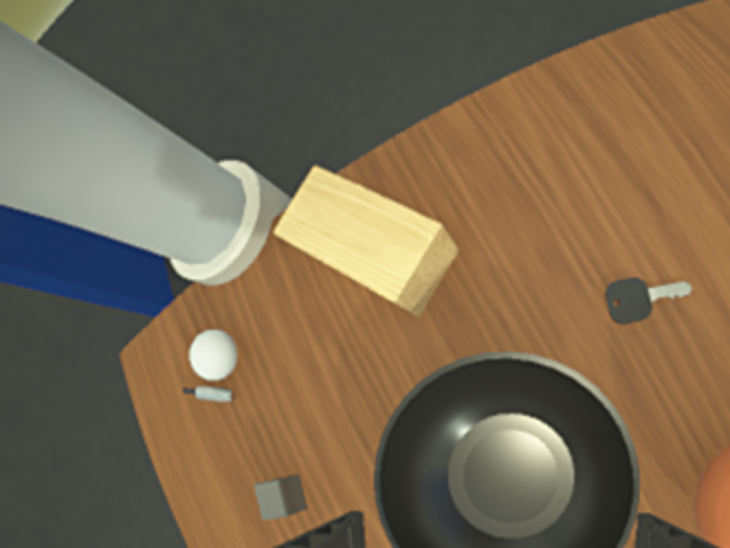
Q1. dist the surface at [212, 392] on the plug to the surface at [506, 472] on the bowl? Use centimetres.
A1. 20 cm.

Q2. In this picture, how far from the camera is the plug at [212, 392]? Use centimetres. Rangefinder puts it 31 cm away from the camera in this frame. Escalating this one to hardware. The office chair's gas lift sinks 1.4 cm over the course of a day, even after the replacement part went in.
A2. 31 cm.

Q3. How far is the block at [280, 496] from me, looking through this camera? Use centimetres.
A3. 25.3 cm.

